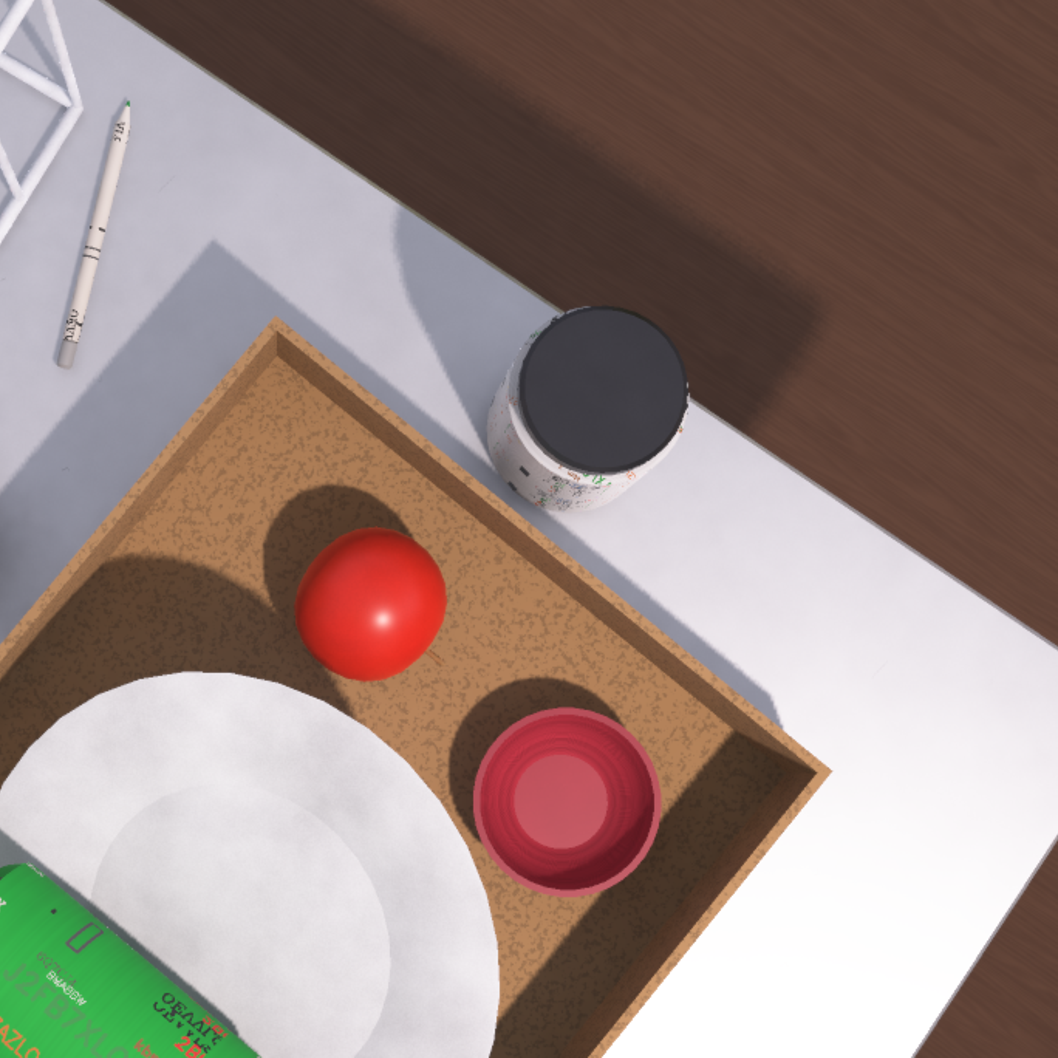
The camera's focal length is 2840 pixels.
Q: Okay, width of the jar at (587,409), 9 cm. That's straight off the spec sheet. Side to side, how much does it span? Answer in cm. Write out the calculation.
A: Real size: about 9.0 cm (from the question)
Answer: 9.0 cm
